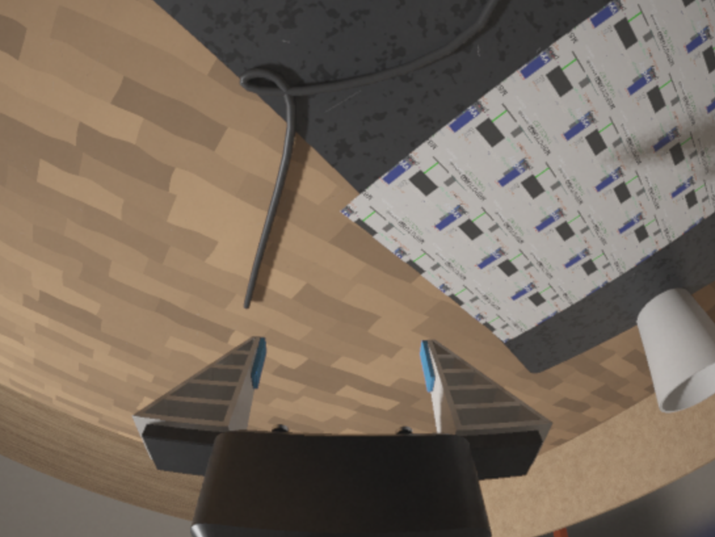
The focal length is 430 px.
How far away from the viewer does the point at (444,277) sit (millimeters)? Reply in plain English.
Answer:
The point at (444,277) sits about 317 mm away.
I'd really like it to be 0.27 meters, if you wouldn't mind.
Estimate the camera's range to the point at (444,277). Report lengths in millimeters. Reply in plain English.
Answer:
It's 317 mm away.
